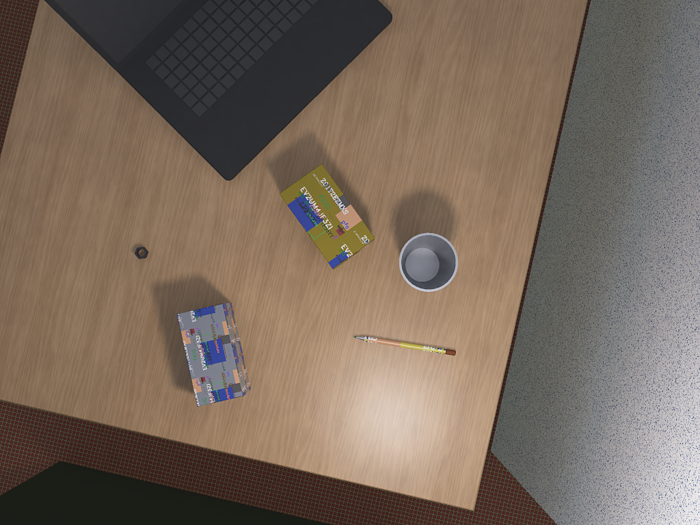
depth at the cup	45 inches
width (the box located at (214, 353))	3.1 inches
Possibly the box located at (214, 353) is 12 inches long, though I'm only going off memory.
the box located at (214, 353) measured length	4.9 inches
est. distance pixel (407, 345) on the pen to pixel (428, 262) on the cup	4.8 inches
